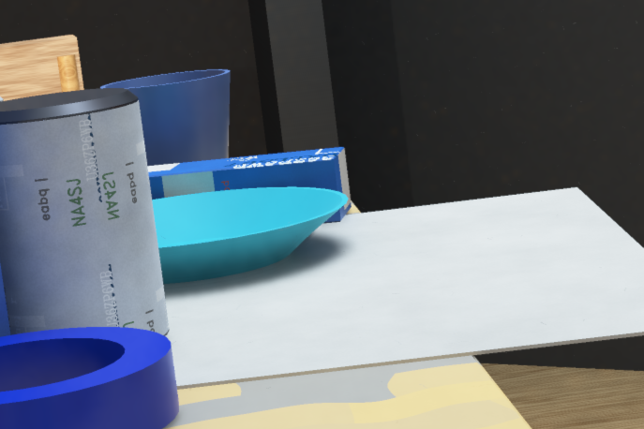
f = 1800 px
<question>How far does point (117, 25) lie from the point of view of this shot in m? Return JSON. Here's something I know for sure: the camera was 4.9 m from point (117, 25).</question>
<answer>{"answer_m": 4.9}</answer>
